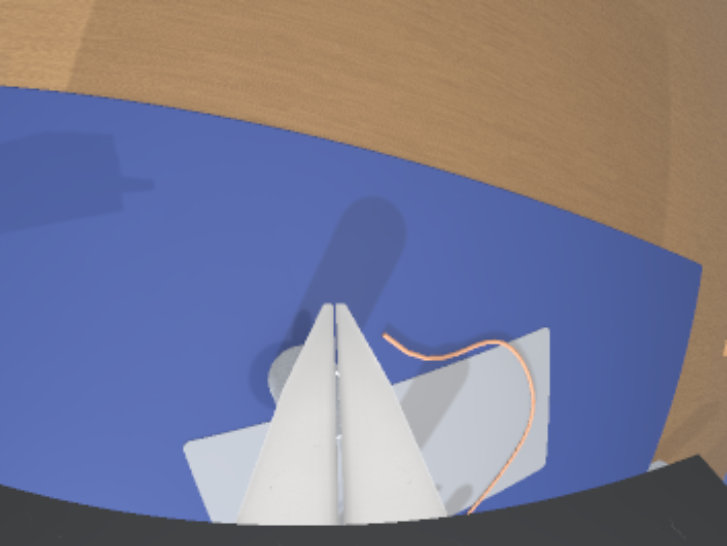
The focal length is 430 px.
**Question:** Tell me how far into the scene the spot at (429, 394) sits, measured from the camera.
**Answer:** ~54.5 cm.

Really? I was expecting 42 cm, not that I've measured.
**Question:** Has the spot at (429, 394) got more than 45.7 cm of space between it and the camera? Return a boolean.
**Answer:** True

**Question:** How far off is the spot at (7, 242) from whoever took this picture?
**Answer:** ~33.8 cm.

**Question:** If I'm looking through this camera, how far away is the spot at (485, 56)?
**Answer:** ~126.7 cm.

